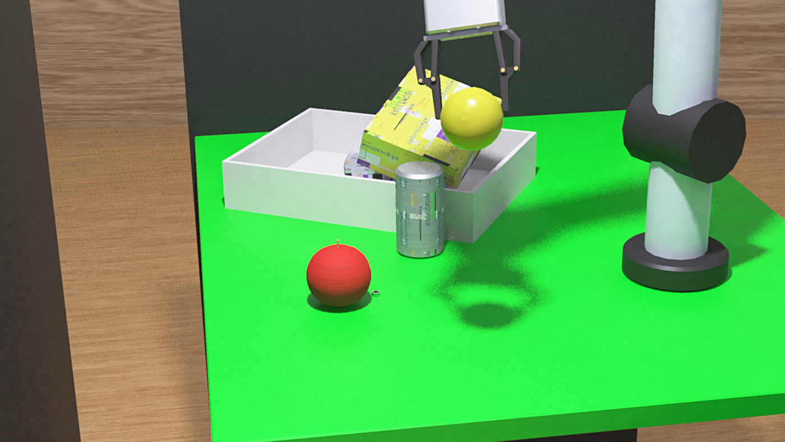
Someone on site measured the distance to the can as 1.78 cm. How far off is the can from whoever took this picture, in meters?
About 1.78m, going by the photo. Is 1.78 cm a typo?
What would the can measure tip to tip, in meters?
0.13m.
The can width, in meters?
0.06m.
